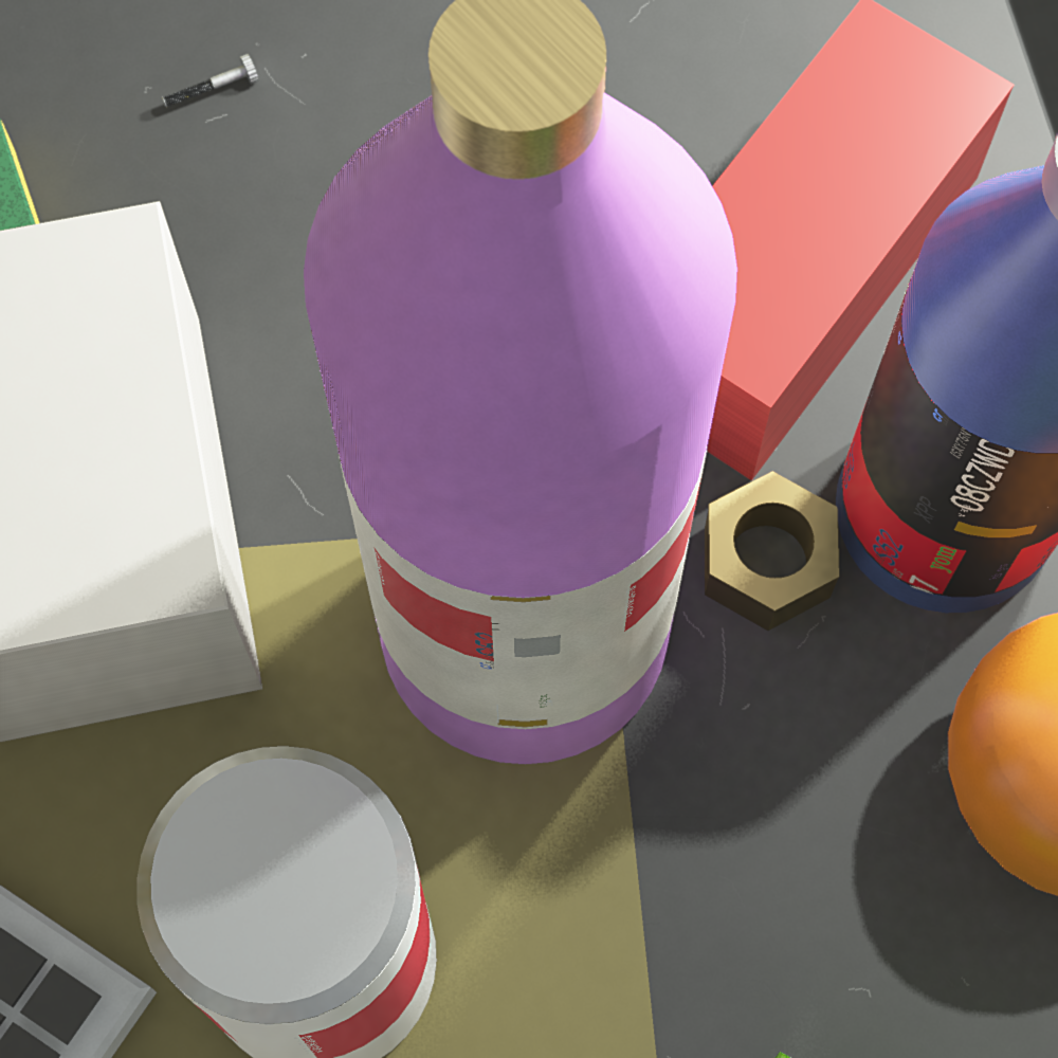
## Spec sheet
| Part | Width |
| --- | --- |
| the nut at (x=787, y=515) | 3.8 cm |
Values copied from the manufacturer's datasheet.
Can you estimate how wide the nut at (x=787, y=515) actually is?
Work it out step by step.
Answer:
Physical size = 3.8 cm (your figure)
No estimate is needed, so the answer is 3.8 cm.
